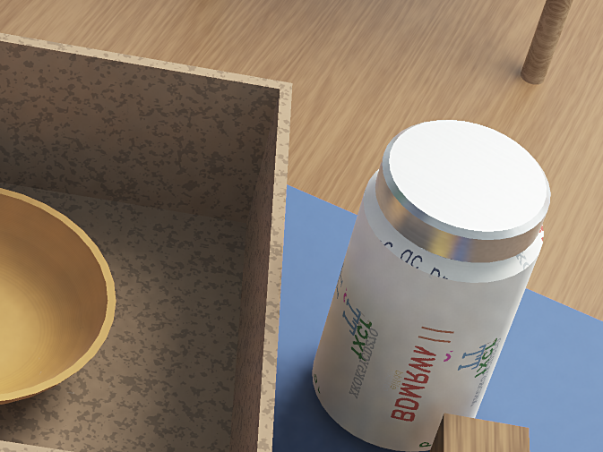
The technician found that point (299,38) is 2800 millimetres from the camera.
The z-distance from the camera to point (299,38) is 2800 millimetres.
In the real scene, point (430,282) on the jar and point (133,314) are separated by 168 millimetres, point to point.
